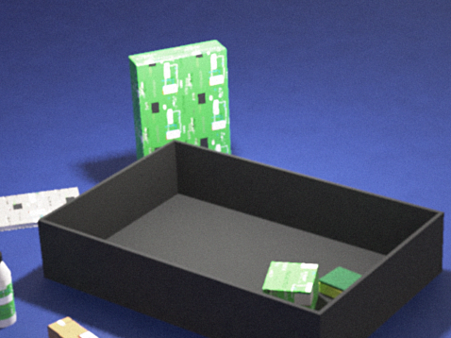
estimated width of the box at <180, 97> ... 0.19 m
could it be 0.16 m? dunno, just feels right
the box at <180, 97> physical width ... 0.19 m
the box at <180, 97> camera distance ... 2.74 m
